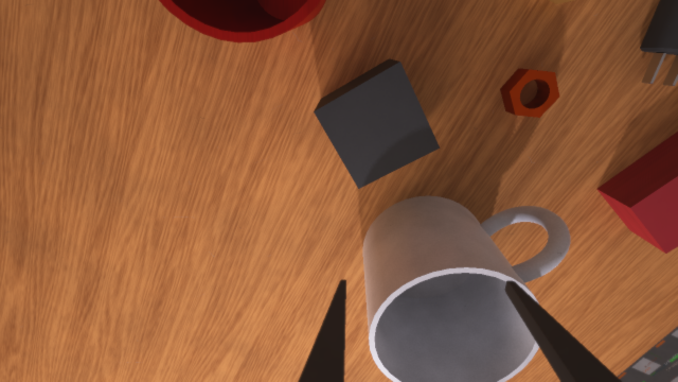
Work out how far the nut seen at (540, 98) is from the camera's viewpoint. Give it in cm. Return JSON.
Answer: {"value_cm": 19.9}
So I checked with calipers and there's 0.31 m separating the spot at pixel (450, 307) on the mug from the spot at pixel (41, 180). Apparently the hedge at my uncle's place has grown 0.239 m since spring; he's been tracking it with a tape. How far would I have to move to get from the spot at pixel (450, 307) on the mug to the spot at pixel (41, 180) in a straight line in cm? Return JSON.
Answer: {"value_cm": 31}
